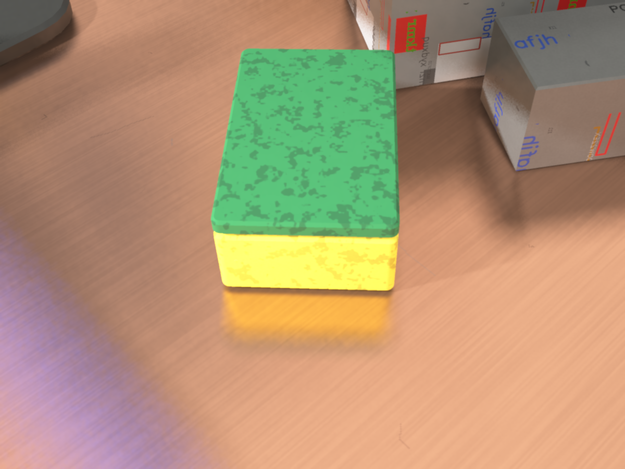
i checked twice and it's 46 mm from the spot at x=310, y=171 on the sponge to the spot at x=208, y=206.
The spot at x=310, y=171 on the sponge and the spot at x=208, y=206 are 46 mm apart.
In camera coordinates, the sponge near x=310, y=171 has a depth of 207 mm.
